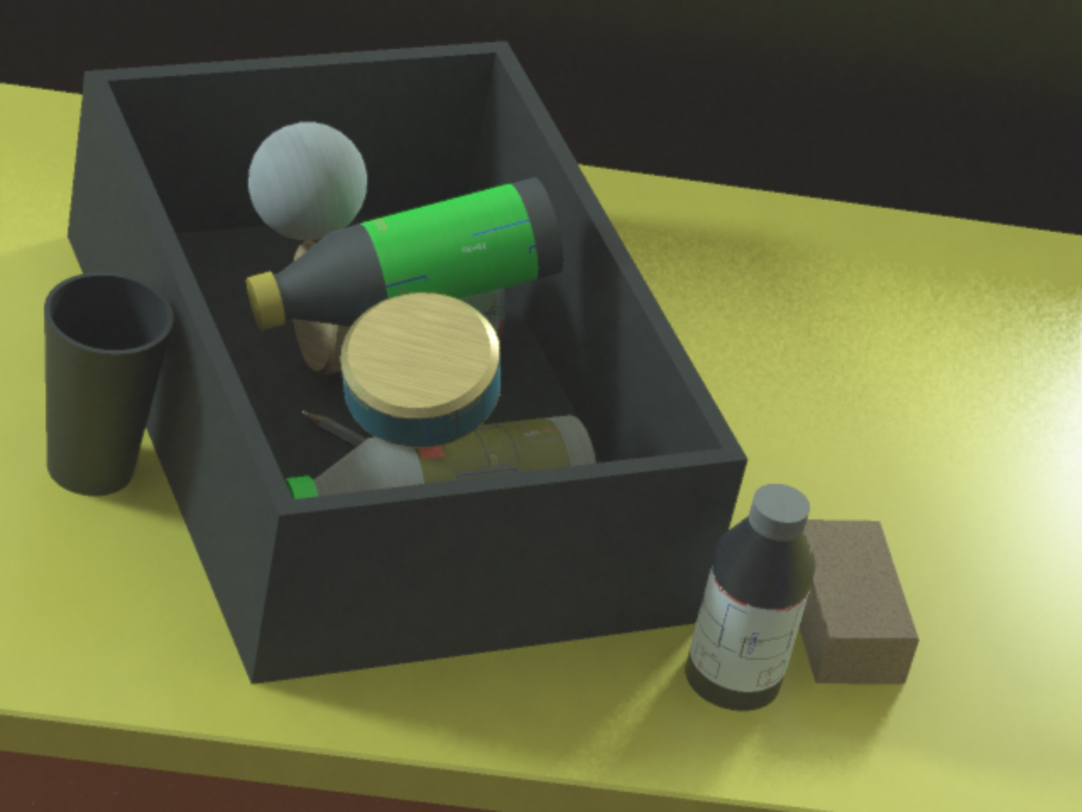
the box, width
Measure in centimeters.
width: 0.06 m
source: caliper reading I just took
6
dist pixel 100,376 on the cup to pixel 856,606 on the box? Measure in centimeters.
47
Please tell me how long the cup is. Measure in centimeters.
14
